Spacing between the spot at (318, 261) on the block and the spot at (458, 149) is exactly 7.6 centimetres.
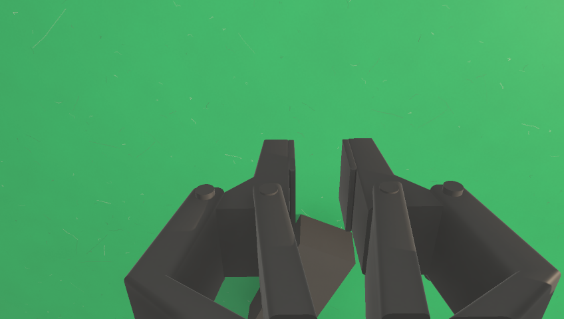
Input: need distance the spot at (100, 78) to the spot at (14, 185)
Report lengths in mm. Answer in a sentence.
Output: Going straight from the spot at (100, 78) to the spot at (14, 185) covers 77 mm.
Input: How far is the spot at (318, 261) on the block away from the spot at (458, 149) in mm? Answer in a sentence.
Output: The 3D distance between the spot at (318, 261) on the block and the spot at (458, 149) comes to 76 mm.
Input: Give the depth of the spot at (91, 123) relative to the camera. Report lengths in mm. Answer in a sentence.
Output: Relative to the camera, the spot at (91, 123) sits at a depth of 176 mm.
